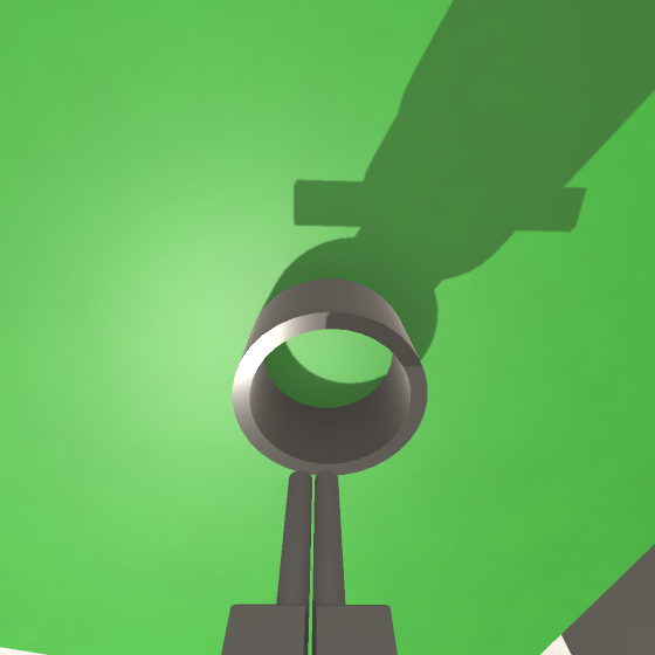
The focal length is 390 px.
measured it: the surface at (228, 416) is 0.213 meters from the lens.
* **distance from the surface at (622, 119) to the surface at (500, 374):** 0.123 meters
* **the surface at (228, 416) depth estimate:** 0.213 meters
